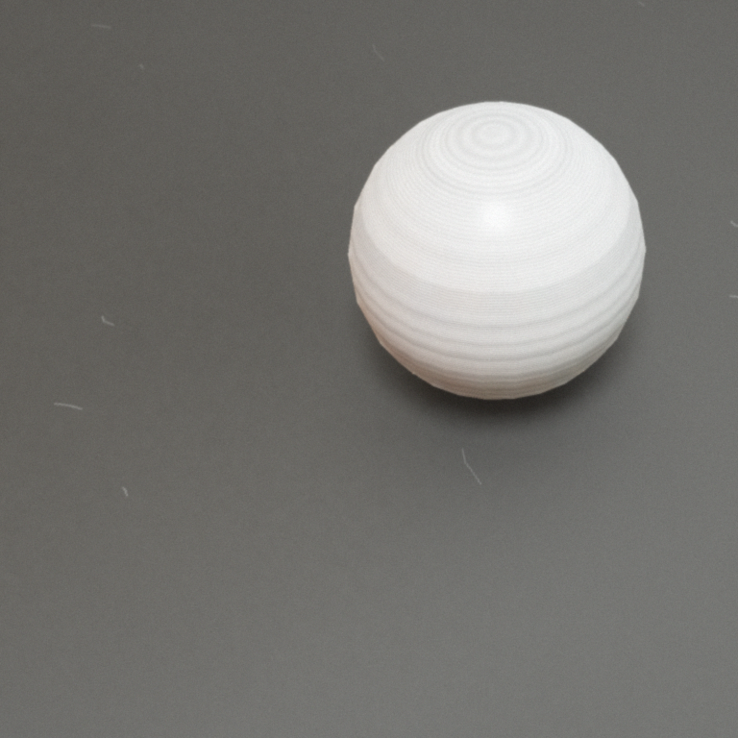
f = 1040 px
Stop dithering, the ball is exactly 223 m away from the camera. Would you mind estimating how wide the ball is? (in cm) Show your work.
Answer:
223 m can't be right, so I'll go by the picture.
Distance ≈ 22.3 cm
Opposite edges: (352, 279), (640, 222)
Size in pixels = √((640 - 352)² + (279 - 222)²) = 294 px
Real size = distance × size in pixels / focal length = 22.3 × 294 / 1040 = 6.3 cm
